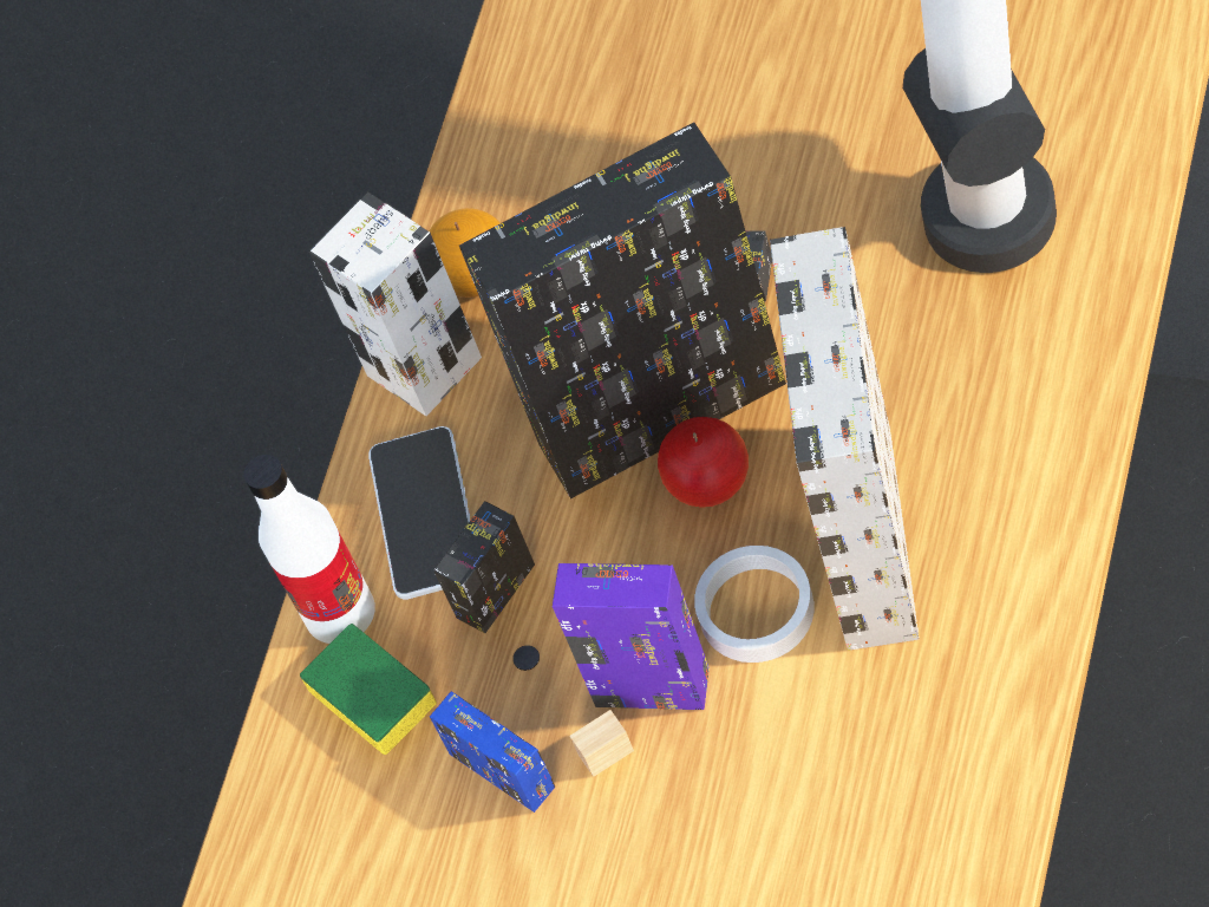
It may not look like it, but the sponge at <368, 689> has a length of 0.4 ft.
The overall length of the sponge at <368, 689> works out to 0.4 ft.
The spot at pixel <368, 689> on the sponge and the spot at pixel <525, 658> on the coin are 0.5 ft apart.
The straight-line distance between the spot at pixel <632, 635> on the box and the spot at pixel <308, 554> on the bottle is 1.1 ft.
